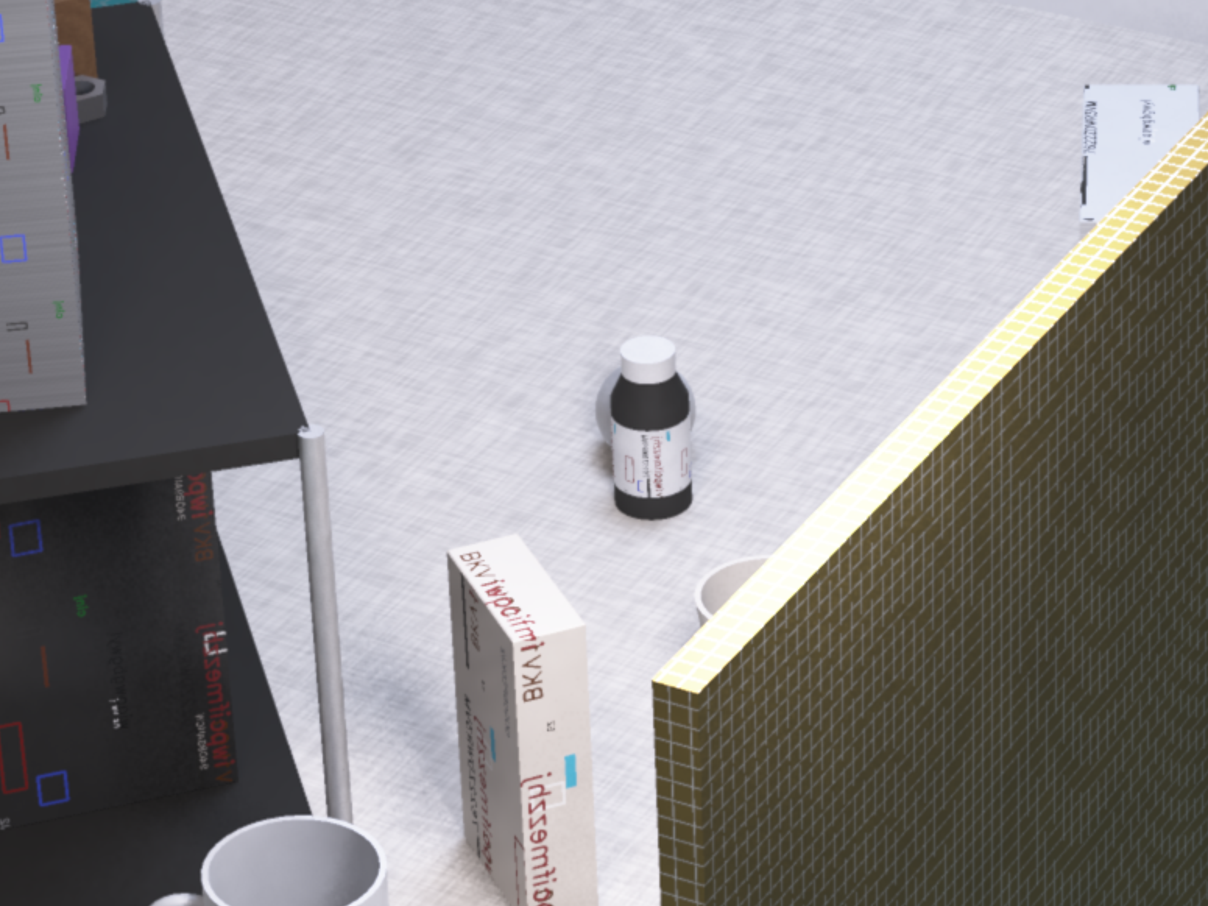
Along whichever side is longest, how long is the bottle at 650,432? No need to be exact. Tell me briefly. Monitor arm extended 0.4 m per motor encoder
About 0.1 m, I think.

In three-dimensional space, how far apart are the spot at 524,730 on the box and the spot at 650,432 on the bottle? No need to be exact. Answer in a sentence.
The distance is about 0.4 m.

